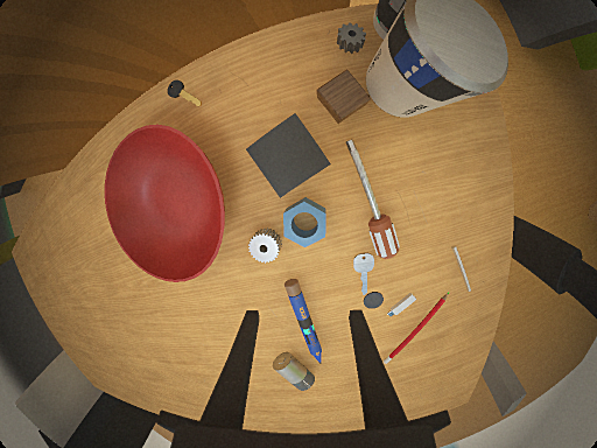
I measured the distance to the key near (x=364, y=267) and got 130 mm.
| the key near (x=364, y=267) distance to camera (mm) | 130 |
